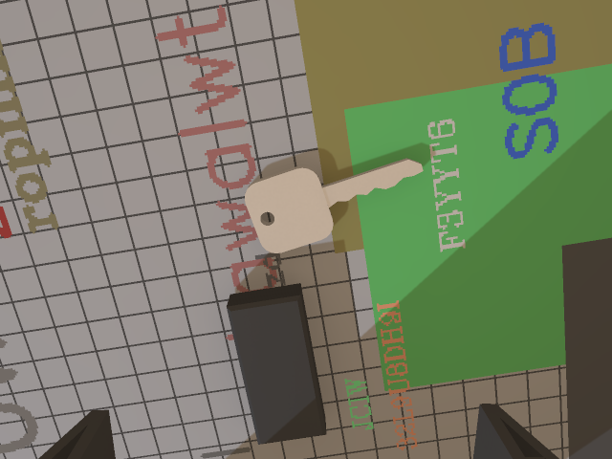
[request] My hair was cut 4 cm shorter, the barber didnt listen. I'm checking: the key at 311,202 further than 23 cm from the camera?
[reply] No.
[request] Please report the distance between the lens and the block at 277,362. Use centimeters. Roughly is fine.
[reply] 16 cm.
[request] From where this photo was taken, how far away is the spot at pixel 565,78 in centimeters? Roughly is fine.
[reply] 15 cm.
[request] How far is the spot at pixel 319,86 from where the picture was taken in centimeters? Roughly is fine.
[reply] 15 cm.
